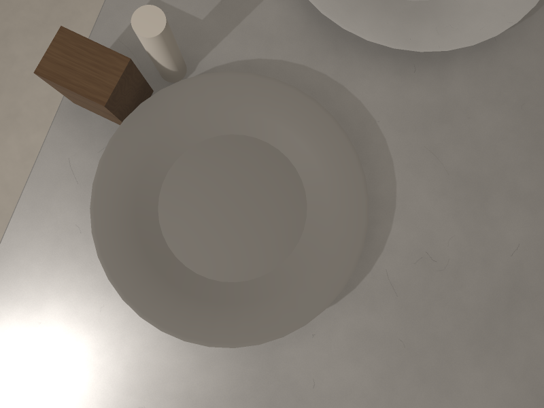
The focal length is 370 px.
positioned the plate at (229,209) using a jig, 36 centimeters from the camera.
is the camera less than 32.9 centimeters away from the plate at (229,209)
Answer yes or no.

No

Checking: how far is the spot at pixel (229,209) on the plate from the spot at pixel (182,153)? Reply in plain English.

7.2 centimeters

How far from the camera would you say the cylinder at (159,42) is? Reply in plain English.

The depth is 30.5 centimeters.

